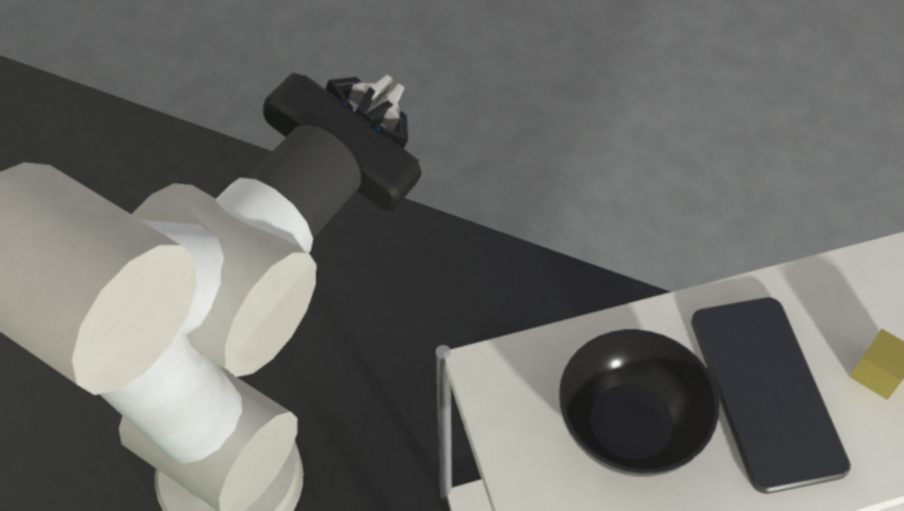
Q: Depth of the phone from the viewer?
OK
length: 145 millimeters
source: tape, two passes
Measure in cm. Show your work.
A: True size: about 14.5 cm (given)
Opposite edges: (736, 302), (805, 485)
Apparent size = sqrt((805 - 736)^2 + (485 - 302)^2) = 196 px
Focal length: about 1080 px
Distance = focal length * true size / apparent size = 1080 * 14.5 / 196 = 79.9 cm
